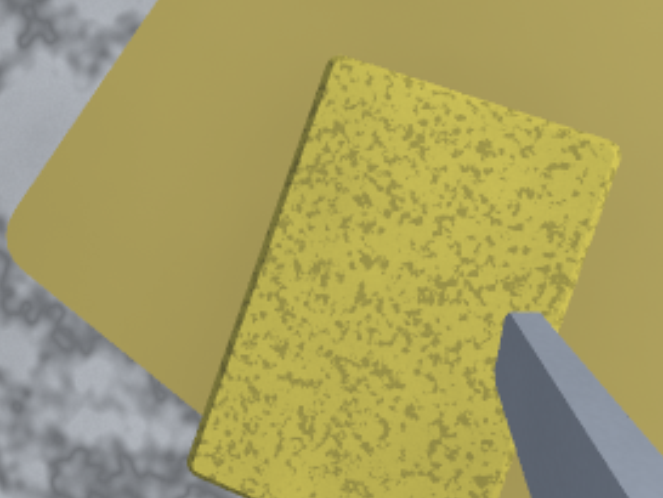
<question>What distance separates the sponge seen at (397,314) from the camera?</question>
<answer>14.8 cm</answer>
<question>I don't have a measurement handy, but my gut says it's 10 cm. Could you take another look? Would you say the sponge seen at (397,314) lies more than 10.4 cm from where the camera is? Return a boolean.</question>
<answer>true</answer>
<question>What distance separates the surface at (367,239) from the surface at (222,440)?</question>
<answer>5.8 cm</answer>
